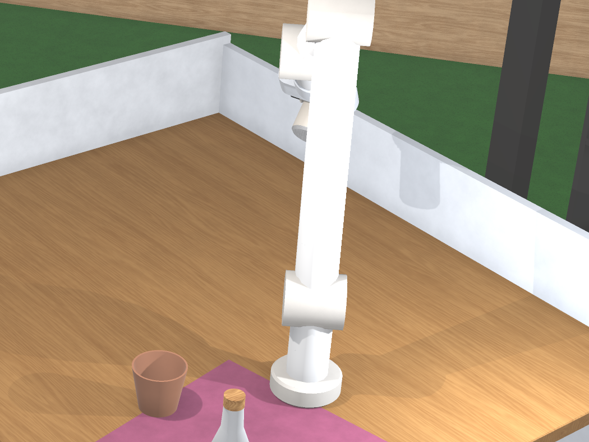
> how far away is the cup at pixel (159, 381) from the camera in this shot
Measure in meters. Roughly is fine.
2.5
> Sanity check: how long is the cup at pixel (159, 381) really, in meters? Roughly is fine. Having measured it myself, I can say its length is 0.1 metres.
0.1
